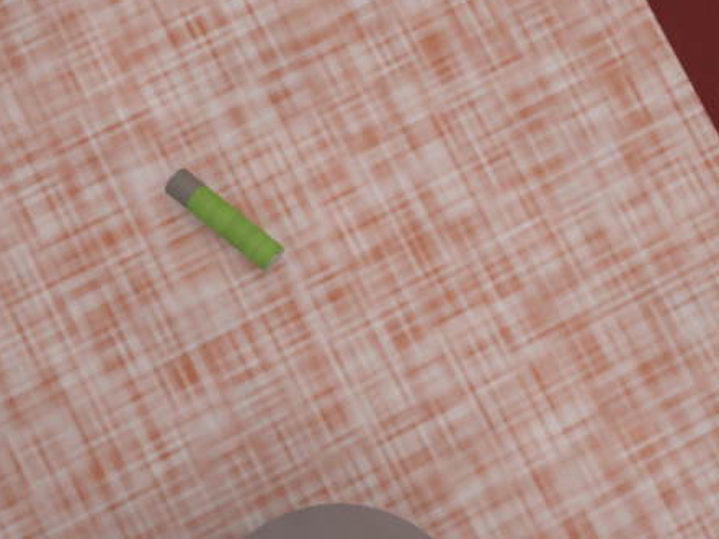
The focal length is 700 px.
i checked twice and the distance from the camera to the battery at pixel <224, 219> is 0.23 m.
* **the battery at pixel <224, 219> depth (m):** 0.23
